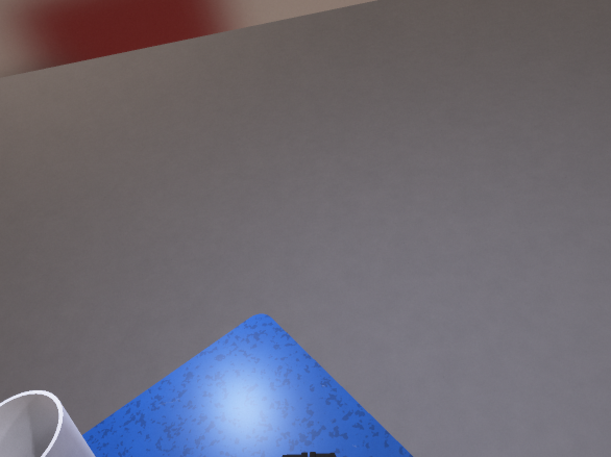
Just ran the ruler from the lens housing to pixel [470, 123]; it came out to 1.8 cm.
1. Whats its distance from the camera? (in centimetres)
That 1.8 cm doesn't fit this picture. I'd estimate 238.2 cm.
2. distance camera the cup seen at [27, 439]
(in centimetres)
39.1 cm, roughly.
